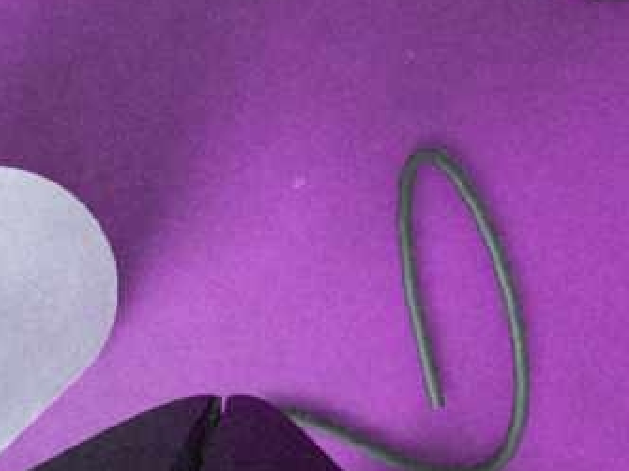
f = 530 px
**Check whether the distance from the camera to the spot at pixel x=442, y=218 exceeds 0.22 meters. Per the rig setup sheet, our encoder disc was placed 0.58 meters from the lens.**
no

